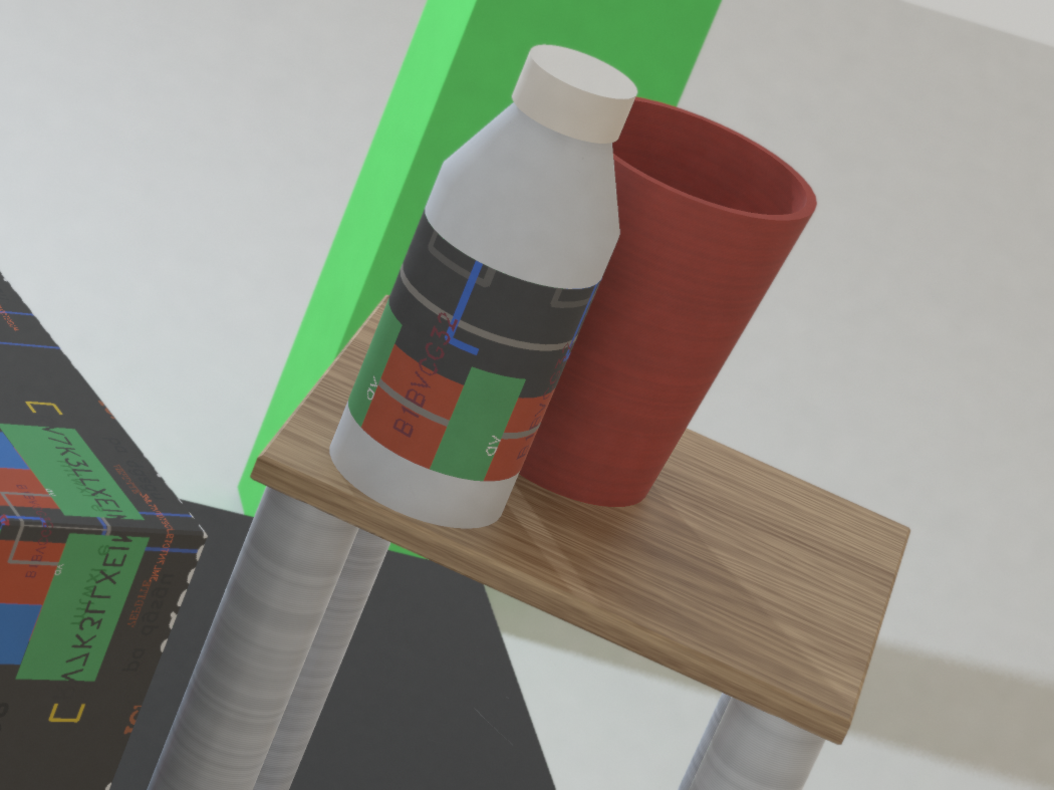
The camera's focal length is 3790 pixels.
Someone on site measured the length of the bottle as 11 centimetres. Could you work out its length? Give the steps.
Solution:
Real size = 11.0 cm (from the question)
No estimate is needed, so the answer is 11.0 cm.
